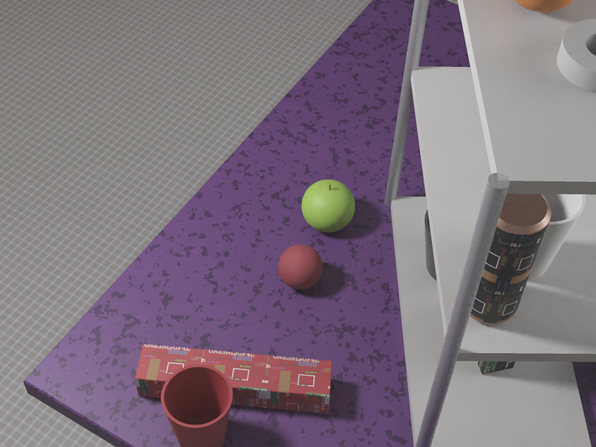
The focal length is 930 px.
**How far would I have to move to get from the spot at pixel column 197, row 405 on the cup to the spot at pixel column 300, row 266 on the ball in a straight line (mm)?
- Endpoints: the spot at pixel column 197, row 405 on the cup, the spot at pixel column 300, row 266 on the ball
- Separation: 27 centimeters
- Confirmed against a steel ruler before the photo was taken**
270 mm

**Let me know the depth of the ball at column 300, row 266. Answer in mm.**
1448 mm

